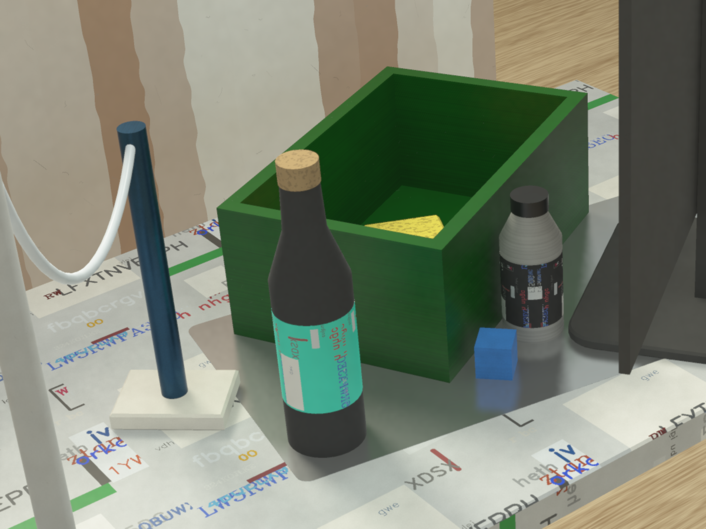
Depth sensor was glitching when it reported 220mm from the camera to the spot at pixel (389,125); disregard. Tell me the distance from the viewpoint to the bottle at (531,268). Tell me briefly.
I'd estimate 1265mm.
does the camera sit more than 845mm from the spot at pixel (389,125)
yes
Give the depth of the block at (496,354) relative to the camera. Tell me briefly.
It's about 1248mm away.
